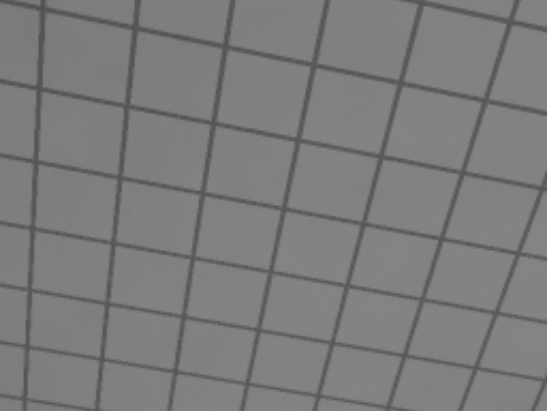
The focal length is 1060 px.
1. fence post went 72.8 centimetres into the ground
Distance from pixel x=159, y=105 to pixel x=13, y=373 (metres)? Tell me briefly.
Estimated: 0.081 m.
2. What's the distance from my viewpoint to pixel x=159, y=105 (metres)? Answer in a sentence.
The depth is 0.207 m.
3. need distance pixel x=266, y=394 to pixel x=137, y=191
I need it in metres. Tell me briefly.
Roughly 0.06 m.
